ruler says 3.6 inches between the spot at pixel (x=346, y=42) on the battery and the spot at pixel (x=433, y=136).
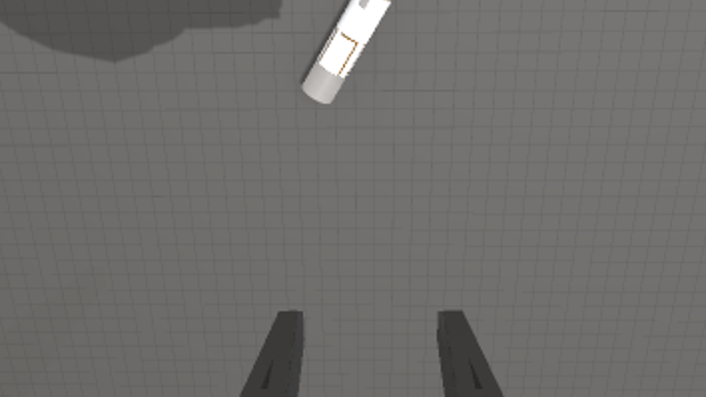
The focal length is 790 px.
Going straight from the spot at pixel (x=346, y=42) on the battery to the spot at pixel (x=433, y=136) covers 3.6 inches.
